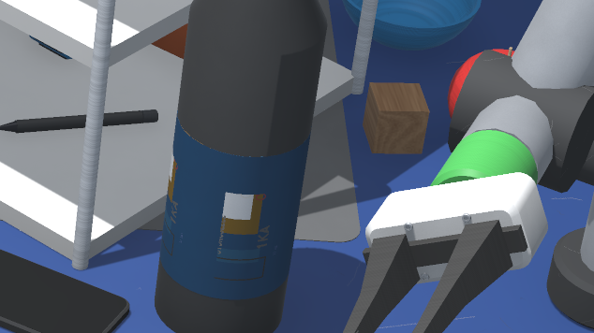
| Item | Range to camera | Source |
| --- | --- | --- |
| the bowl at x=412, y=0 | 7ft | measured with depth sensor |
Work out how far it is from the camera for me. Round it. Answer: 7ft.
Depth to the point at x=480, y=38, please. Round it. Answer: Approx. 7ft.
